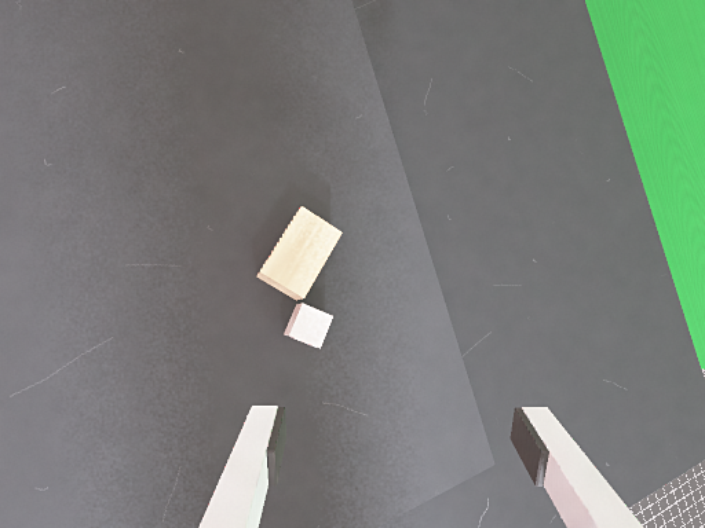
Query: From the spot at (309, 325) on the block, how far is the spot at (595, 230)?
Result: 25.4 centimetres.
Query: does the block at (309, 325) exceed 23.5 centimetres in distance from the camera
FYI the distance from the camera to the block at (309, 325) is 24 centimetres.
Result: Yes.
